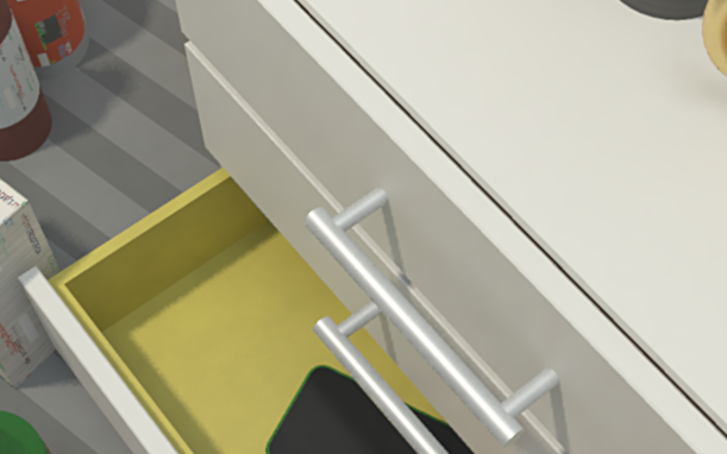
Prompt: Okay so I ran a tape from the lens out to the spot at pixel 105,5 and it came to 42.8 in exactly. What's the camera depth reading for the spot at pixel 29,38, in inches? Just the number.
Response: 39.3

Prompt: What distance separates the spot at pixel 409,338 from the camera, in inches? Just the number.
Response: 22.7

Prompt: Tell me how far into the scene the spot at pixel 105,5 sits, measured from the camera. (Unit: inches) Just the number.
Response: 42.8

